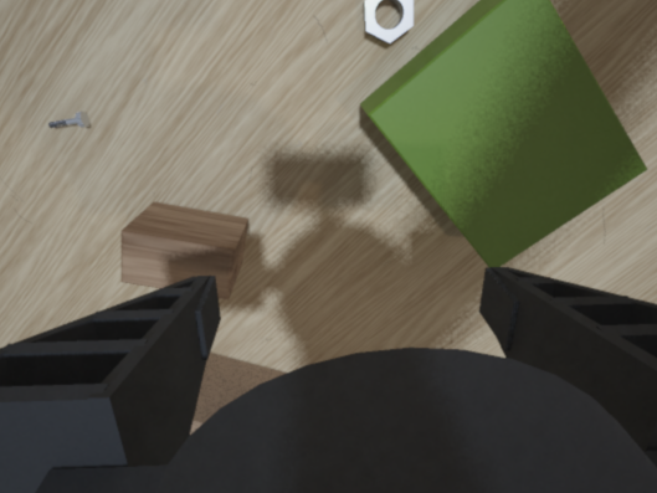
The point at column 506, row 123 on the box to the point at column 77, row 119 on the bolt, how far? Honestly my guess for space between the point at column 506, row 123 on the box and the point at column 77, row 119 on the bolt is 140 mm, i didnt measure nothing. About 187 mm
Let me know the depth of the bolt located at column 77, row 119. About 190 mm
